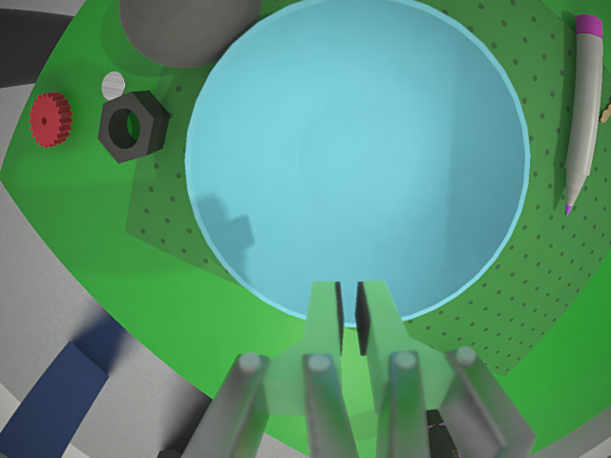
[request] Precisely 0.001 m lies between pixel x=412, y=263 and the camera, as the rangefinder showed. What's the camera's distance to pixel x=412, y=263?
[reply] Roughly 0.173 m. The 0.001 m figure must have the wrong number or unit.
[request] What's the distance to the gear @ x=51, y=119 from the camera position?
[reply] 0.161 m
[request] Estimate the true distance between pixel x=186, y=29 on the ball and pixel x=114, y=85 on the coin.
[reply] 0.101 m
